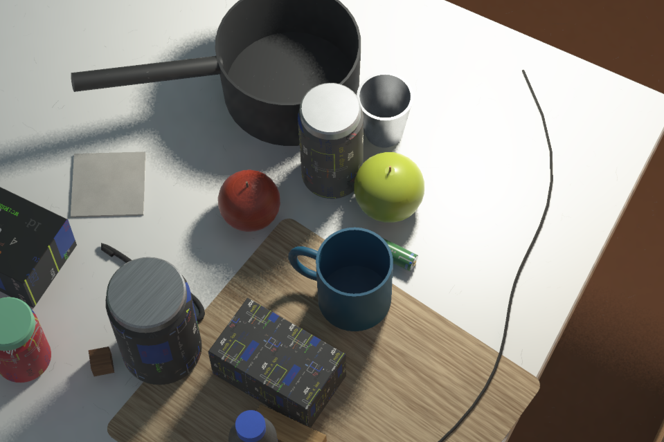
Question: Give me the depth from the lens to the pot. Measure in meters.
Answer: That's 1.92 metres.

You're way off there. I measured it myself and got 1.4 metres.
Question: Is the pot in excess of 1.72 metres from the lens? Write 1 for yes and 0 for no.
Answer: 0

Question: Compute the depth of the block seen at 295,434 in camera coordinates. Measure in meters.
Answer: The camera is 1.23 metres from the block seen at 295,434.

